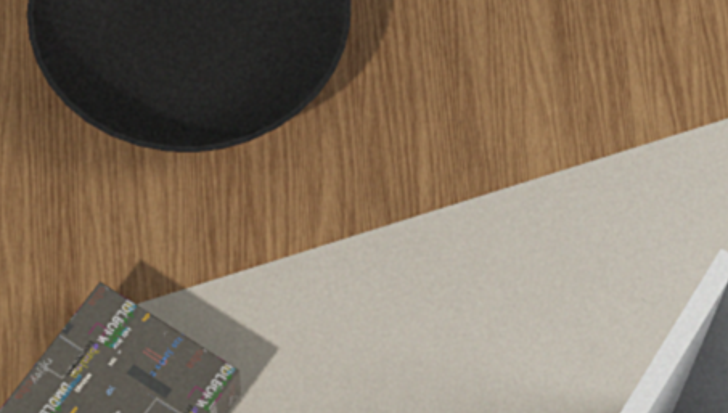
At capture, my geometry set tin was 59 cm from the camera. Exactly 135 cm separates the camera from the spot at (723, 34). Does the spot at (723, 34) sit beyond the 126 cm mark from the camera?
yes

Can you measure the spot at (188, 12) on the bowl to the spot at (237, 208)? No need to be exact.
13 cm

